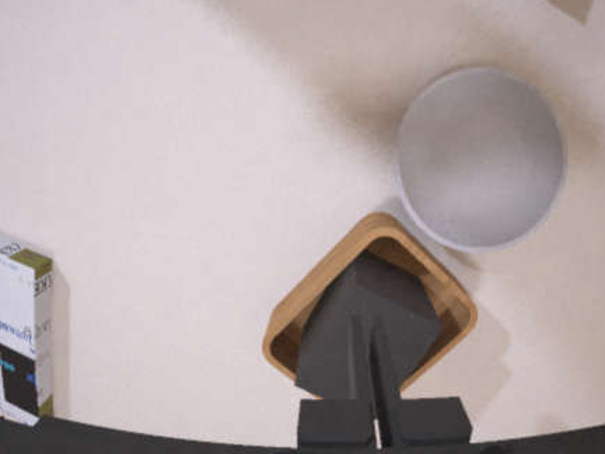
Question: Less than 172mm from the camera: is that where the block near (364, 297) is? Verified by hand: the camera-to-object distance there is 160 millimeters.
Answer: yes

